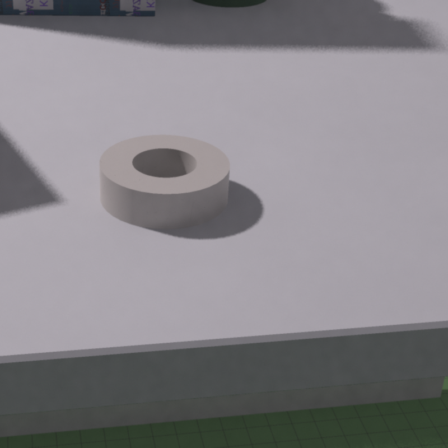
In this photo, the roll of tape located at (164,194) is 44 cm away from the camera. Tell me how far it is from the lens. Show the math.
Depth = 44.0 cm, as given
So the depth is 44.0 cm.
